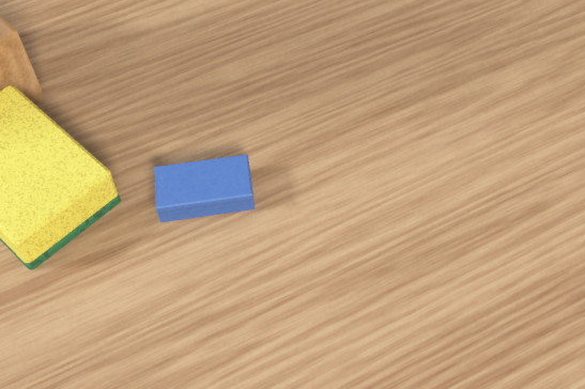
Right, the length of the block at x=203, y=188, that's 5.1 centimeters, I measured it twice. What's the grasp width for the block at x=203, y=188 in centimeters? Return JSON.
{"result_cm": 3.1}

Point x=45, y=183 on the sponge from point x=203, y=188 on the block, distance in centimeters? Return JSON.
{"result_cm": 8.1}

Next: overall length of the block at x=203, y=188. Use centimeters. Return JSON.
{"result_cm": 5.1}

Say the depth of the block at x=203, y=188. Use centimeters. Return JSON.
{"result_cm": 47.2}

